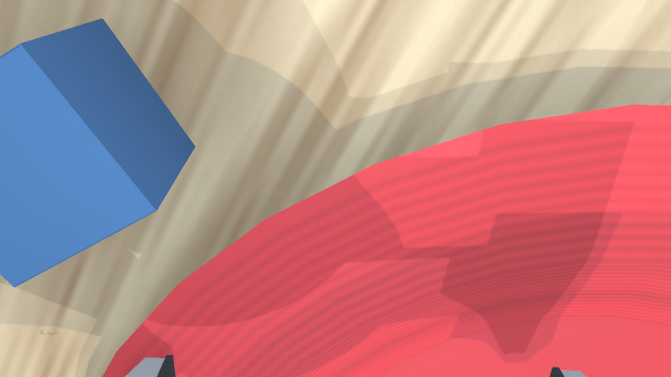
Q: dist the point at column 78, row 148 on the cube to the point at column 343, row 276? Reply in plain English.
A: I get 5.4 centimeters.
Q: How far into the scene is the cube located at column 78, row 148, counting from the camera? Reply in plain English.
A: About 6.8 centimeters.
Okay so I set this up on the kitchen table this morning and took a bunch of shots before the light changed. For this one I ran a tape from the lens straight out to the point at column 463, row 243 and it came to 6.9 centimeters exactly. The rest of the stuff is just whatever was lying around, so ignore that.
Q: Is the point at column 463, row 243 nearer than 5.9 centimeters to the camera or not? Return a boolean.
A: False
